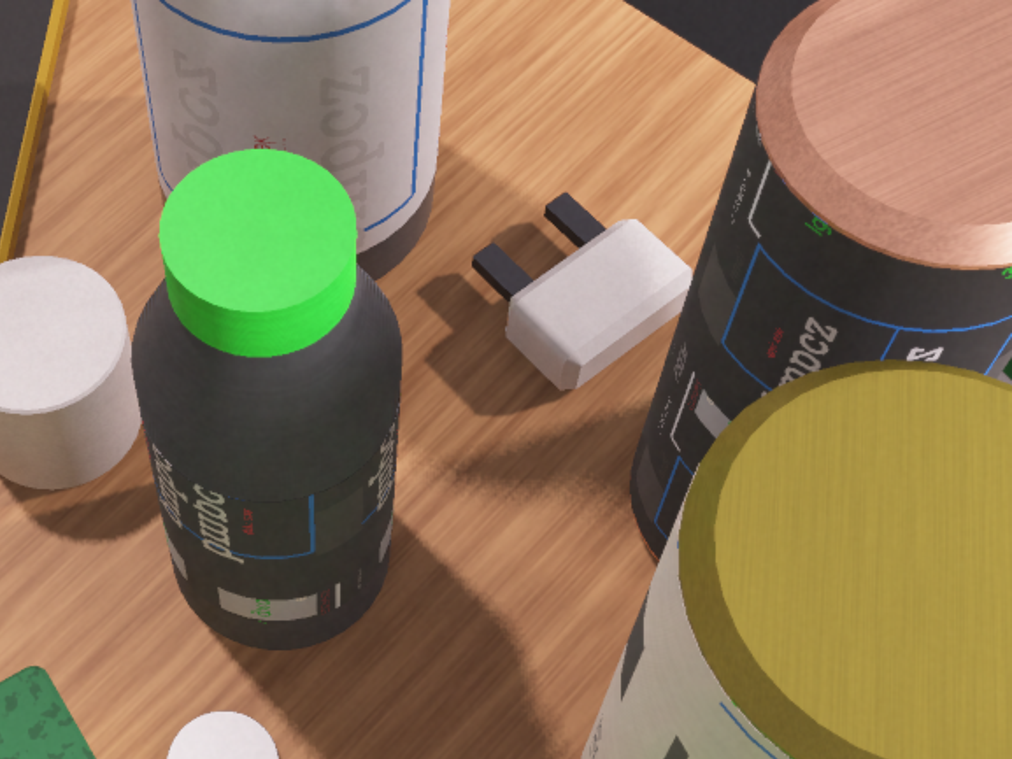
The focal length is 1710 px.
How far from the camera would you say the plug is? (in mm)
372
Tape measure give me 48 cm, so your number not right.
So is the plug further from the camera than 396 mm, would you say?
yep
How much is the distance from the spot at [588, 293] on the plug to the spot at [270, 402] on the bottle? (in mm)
160
